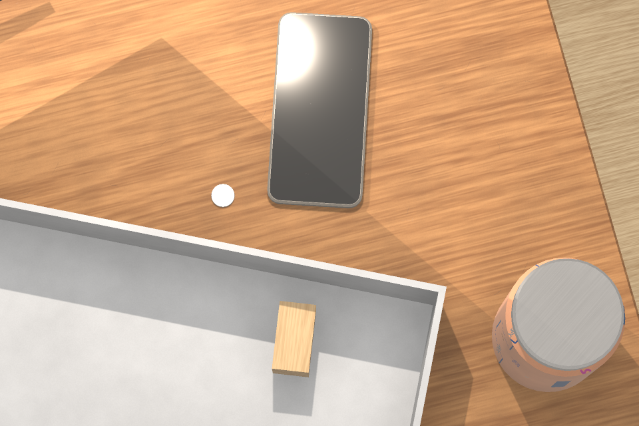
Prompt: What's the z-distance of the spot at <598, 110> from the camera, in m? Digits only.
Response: 2.46

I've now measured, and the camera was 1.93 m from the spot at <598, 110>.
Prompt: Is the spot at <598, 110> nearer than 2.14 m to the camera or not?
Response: Yep

